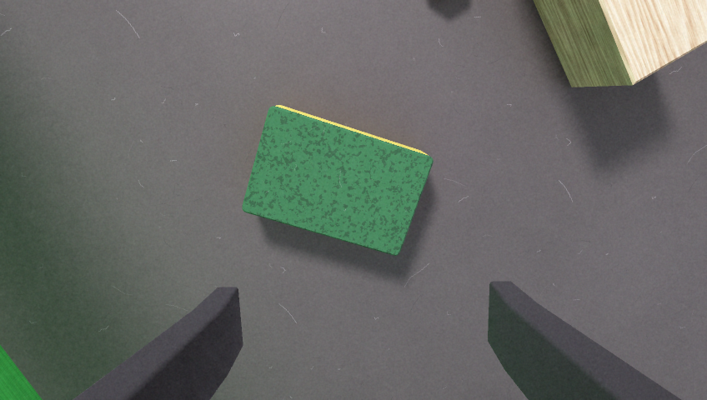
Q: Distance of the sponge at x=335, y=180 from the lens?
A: ~10 inches.
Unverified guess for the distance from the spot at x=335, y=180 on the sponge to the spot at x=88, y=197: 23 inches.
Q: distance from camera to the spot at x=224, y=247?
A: ~11.6 inches.
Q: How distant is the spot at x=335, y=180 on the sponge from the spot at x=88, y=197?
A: ~6.6 inches.
